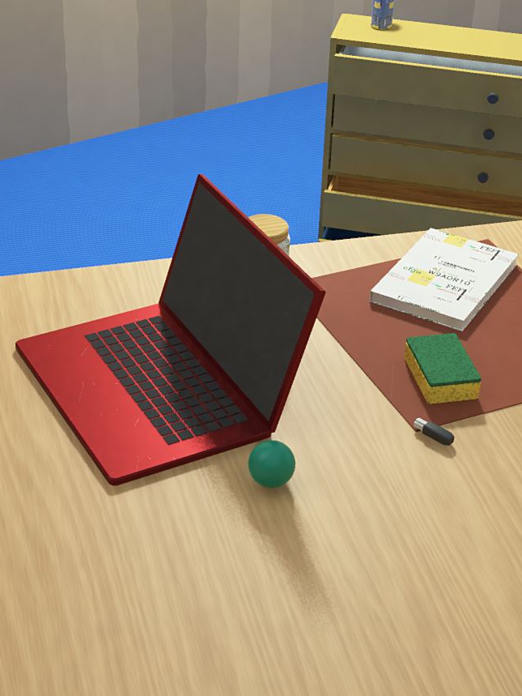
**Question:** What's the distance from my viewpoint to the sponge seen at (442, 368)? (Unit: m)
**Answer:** Around 1.88m

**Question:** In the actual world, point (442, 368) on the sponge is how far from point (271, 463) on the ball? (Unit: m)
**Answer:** Around 0.31m

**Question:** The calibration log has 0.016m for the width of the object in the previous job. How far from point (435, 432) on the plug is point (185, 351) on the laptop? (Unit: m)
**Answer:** Around 0.36m

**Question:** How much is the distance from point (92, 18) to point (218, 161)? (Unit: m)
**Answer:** Around 0.56m

